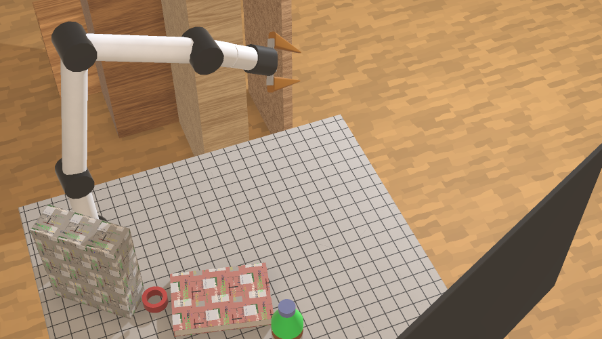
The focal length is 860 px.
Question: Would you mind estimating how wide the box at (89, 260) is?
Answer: 0.7 feet or so.

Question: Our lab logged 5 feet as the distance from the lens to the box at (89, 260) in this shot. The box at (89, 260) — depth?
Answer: That's 5 feet.

